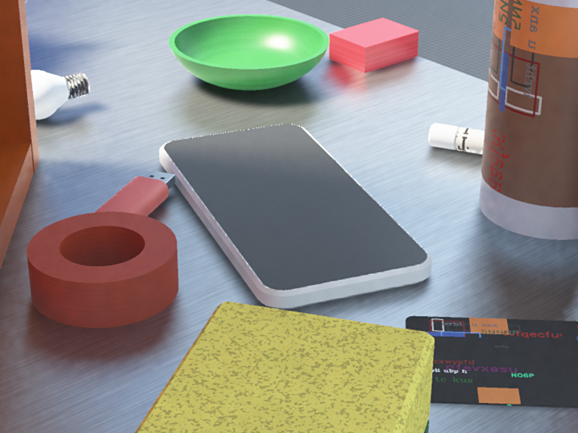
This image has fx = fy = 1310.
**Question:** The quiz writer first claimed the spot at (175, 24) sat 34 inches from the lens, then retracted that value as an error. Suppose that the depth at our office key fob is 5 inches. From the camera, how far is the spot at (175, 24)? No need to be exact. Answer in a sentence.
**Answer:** Along the camera's viewing axis, the spot at (175, 24) is 31 inches out.

